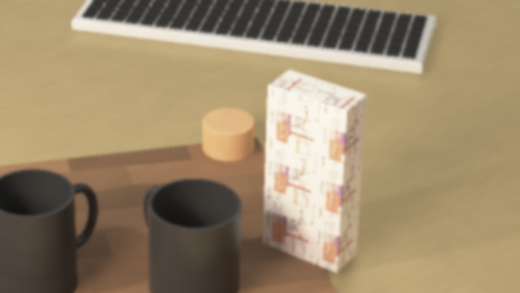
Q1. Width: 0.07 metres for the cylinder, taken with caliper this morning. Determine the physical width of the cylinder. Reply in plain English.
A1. 0.07 metres wide.

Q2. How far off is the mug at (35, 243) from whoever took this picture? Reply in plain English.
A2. The camera is 1.97 metres from the mug at (35, 243).

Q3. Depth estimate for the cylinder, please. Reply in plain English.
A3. That's 2.28 metres.

